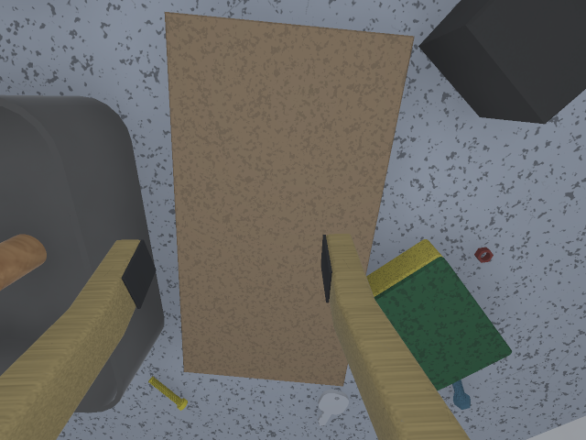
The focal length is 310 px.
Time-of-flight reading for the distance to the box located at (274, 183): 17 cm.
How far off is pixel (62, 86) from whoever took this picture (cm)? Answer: Seen from the camera, pixel (62, 86) lies at a depth of 19 cm.
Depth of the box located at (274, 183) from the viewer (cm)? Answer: The box located at (274, 183) sits 17 cm from the camera.
